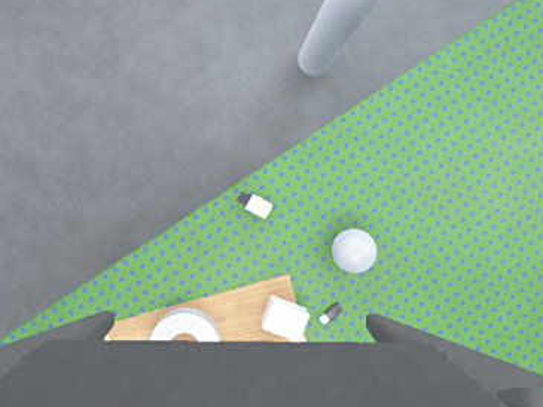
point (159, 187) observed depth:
1.02 m
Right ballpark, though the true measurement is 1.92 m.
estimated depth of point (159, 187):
1.92 m
